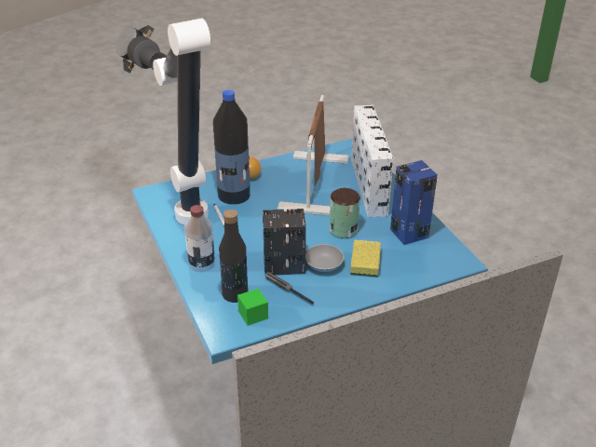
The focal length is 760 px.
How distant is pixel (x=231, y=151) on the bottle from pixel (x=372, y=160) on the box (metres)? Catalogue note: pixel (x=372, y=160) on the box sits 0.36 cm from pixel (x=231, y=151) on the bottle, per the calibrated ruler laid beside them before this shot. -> That 0.36 cm doesn't fit this picture. I'd estimate 0.36 meters.
